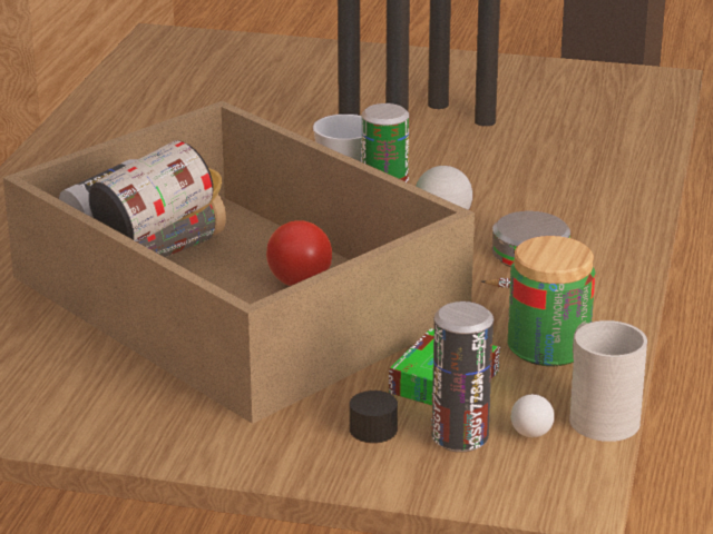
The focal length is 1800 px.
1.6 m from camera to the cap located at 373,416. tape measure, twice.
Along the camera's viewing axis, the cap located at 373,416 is 1.6 m out.
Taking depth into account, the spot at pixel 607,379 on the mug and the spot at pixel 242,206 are 0.6 m apart.
